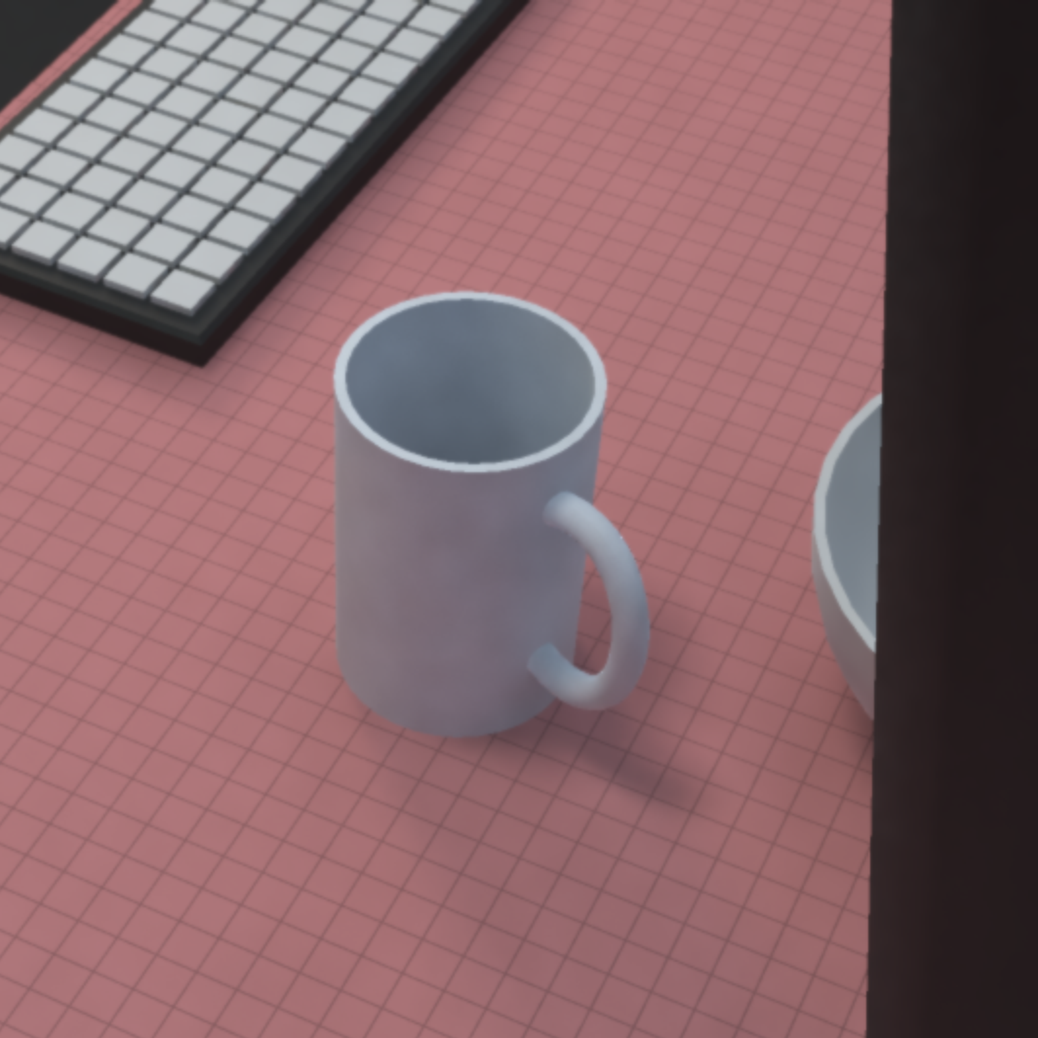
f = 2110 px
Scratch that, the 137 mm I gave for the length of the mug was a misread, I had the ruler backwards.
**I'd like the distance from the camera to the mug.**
556 mm.

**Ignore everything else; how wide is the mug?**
75 mm.

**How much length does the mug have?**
125 mm.

